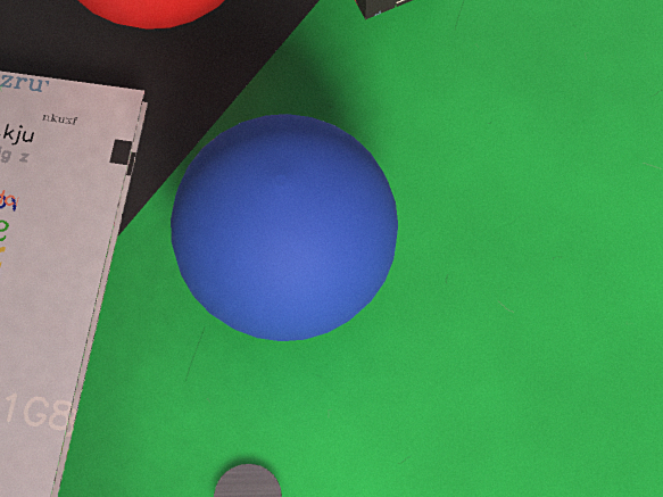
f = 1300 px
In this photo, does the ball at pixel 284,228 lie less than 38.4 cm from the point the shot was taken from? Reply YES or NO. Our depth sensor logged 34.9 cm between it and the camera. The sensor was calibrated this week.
YES

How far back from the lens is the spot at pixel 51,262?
~40.4 cm

